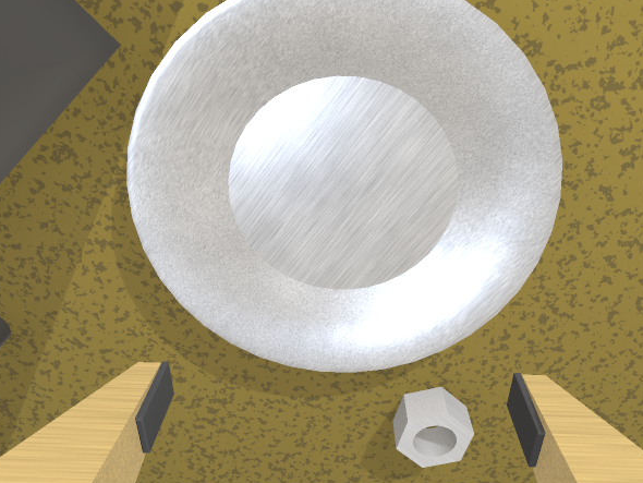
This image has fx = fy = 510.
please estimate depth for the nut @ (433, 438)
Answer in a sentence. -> The camera is 30.5 cm from the nut @ (433, 438).
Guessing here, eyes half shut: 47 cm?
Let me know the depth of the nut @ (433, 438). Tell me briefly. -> Maybe 30.5 cm.
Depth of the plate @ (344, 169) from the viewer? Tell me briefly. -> 23.2 cm.
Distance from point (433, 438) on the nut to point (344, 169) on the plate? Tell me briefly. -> Estimated: 17.5 cm.
